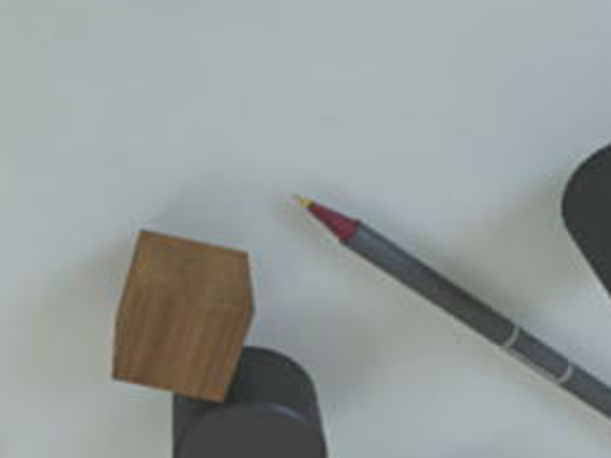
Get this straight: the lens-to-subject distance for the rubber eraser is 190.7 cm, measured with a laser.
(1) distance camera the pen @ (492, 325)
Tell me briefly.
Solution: That's 26.5 cm.
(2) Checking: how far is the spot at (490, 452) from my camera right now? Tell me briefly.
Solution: About 29.6 cm.
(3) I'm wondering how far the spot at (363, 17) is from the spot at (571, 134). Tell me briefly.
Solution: They're about 5.6 cm apart.
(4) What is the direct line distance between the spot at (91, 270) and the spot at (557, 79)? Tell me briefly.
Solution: Around 11.5 cm, point to point.
